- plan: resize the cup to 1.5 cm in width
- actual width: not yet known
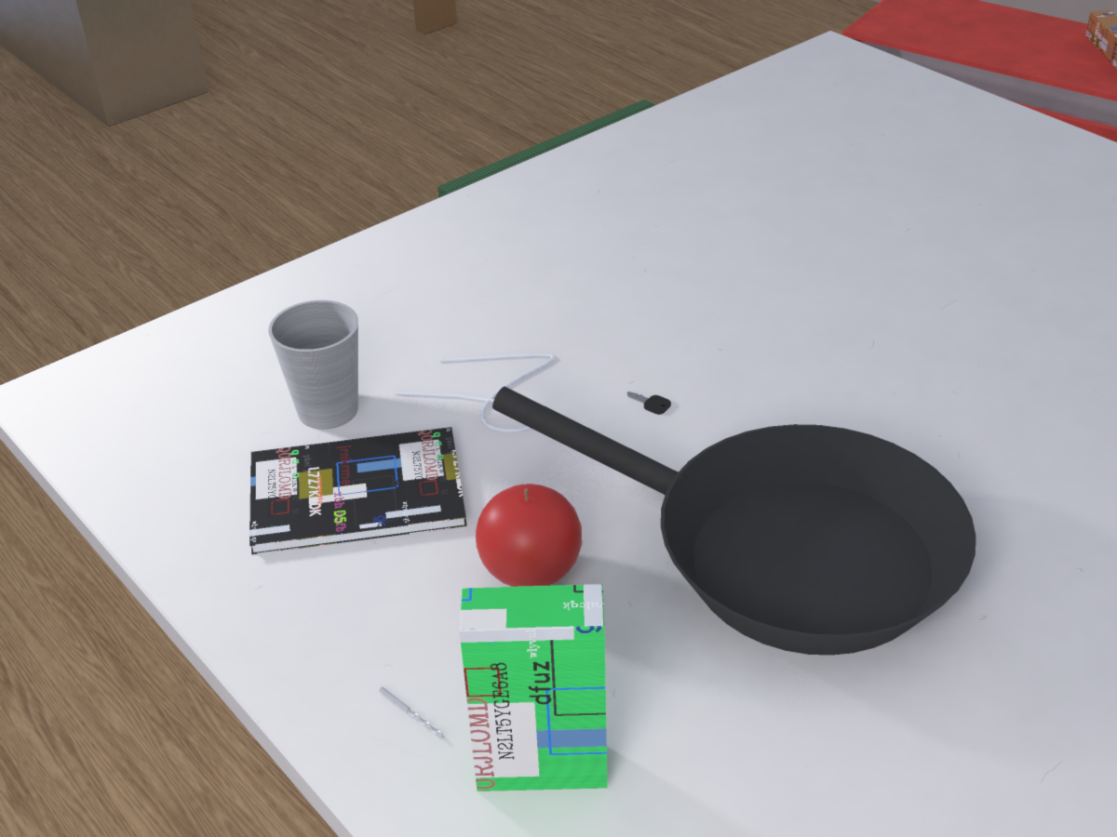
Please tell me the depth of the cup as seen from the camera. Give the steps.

Physical size ≈ 6.6 cm
Edge pixels: (280, 364), (357, 364)
Size in the image = 357 - 280 = 77 px
Focal length ≈ 1420 px
Distance from the camera = focal length · physical size / size in the image = 1420 · 6.6 / 77 = 121.7 cm
